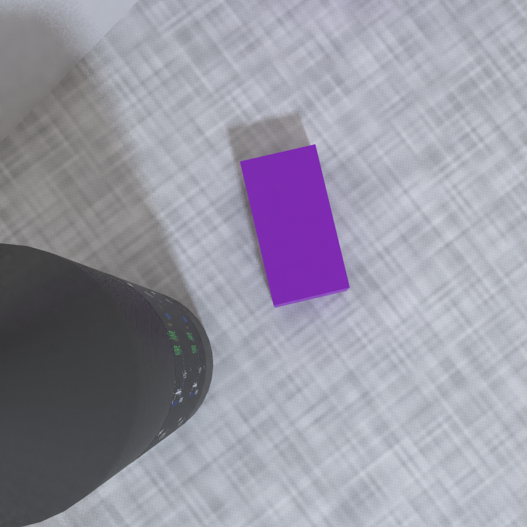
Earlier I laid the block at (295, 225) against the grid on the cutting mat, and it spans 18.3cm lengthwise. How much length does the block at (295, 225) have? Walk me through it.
True size = 18.3 cm (given)
Answer: 18.3 cm
